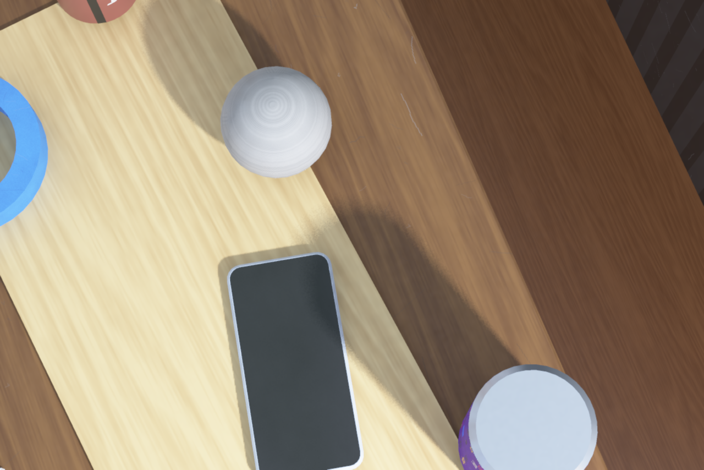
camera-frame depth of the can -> 86 cm
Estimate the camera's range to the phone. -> 97 cm
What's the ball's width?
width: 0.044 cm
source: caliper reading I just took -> It looks closer to 7 cm, so I'd double-check that 0.044 cm.
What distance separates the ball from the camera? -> 94 cm
